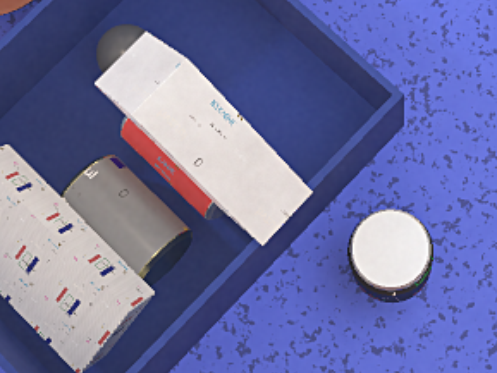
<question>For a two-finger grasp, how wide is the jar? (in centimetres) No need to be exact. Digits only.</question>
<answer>7</answer>
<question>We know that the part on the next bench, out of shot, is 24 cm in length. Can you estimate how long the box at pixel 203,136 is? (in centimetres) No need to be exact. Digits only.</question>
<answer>19</answer>
